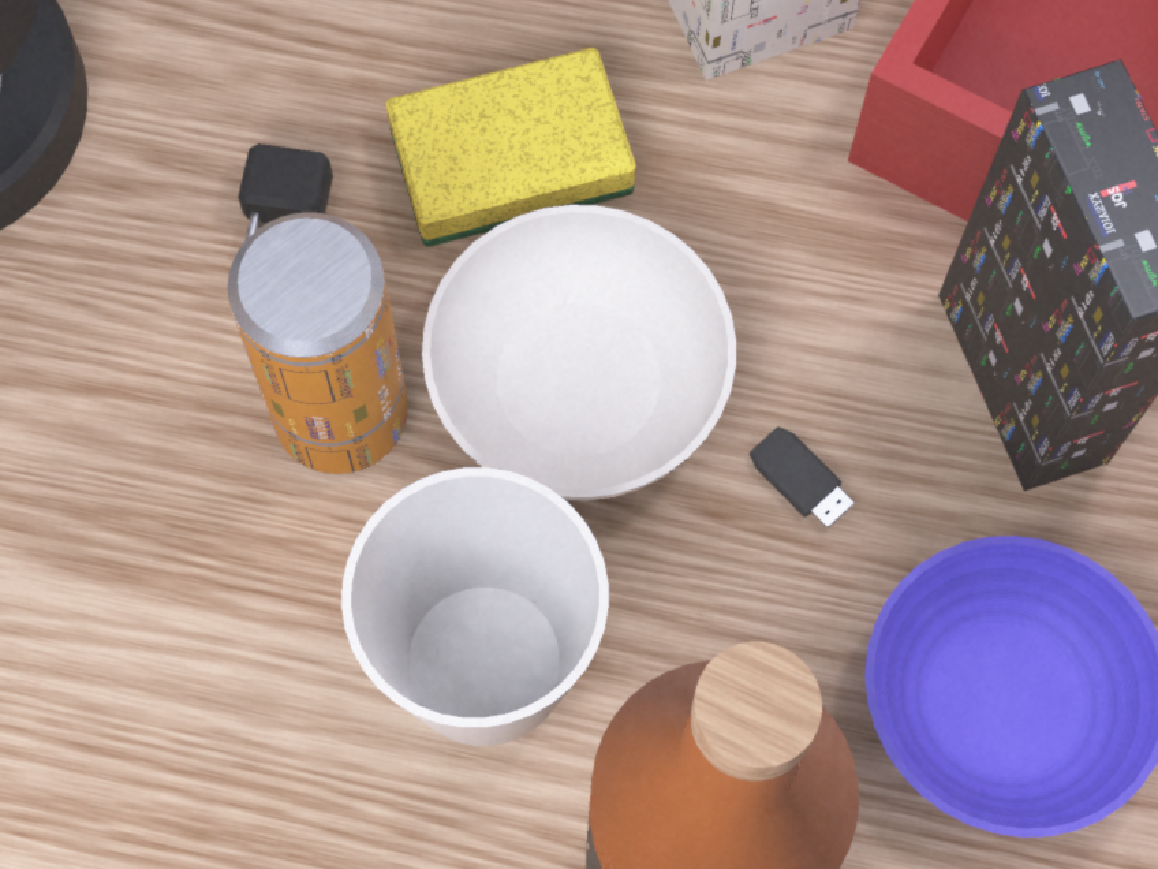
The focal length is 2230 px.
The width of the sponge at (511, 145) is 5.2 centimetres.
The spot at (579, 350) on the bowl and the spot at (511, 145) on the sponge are 7.5 centimetres apart.
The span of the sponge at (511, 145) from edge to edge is 5.2 centimetres.
